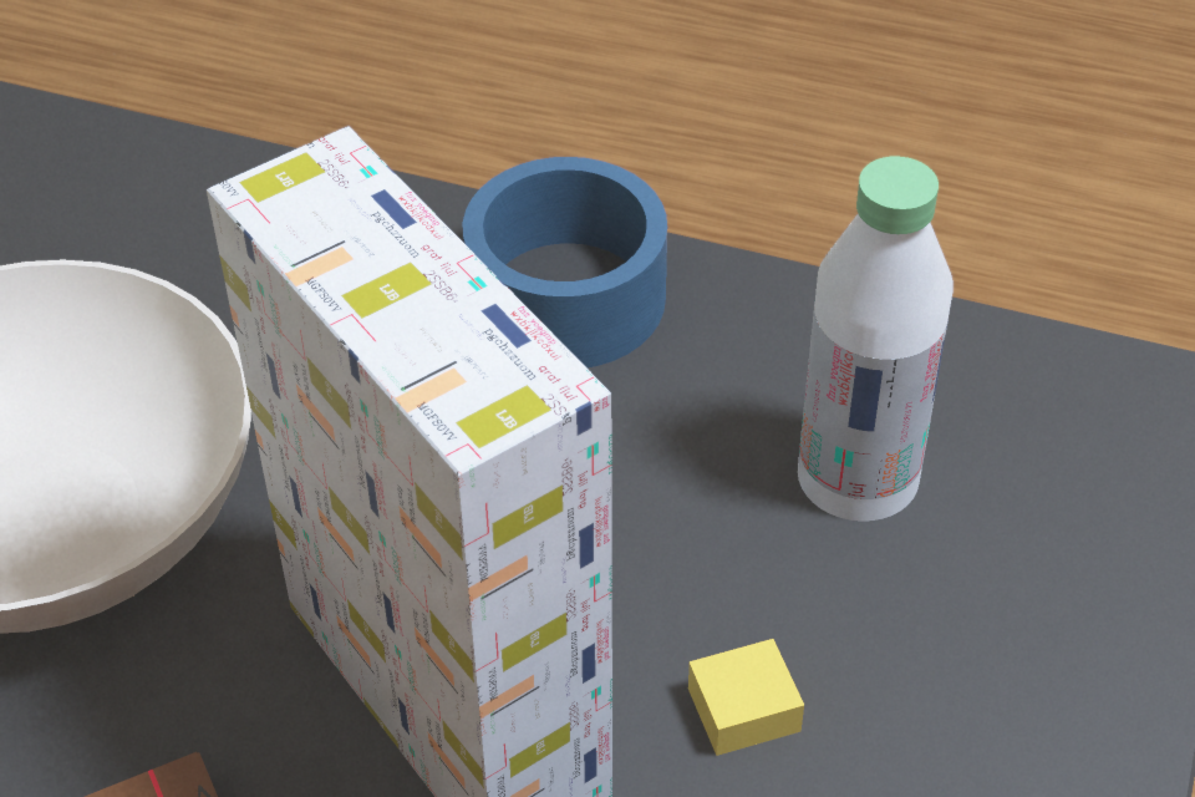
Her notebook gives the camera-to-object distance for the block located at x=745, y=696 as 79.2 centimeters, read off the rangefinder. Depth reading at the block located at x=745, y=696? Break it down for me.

Depth ≈ 79.2 cm, as given
Answer: 79.2 cm
